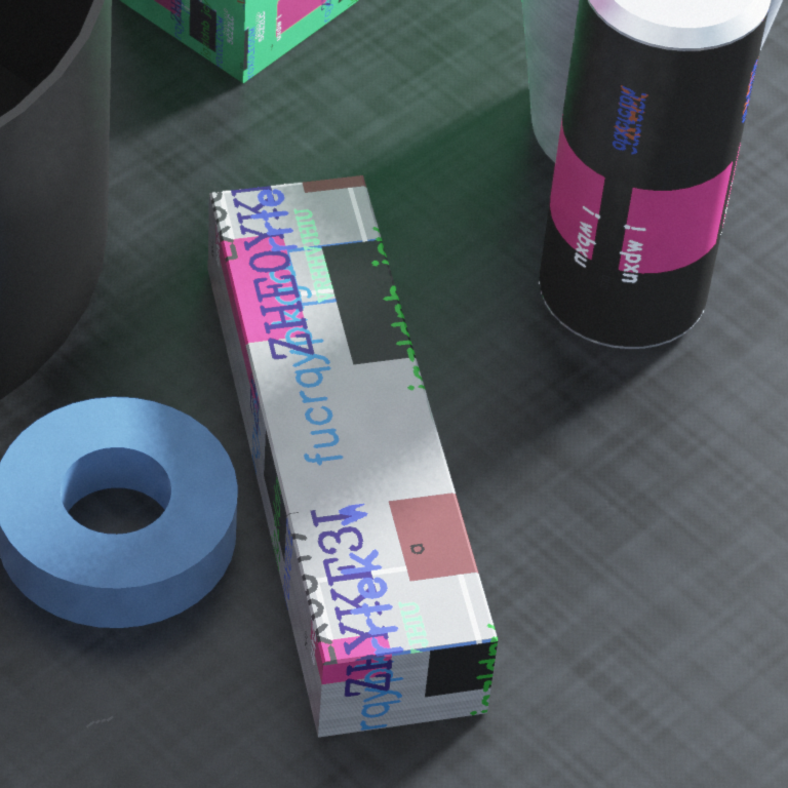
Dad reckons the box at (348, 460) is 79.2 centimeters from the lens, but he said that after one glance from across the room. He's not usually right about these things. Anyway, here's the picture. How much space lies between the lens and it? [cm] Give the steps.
True span ≈ 5.6 cm
Opposite edges: (257, 474), (436, 432)
Span in the image = sqrt((436 - 257)^2 + (474 - 432)^2) = 184 px
Focal length ≈ 2910 px
Distance = focal length * true span / span in the image = 2910 * 5.6 / 184 = 88.6 cm
